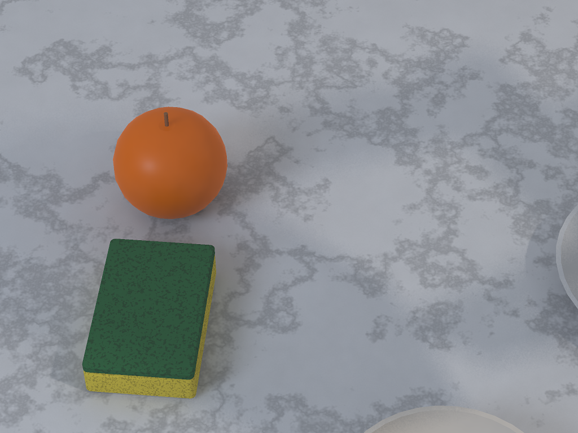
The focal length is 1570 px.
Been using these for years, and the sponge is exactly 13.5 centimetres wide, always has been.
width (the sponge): 13.5 centimetres.
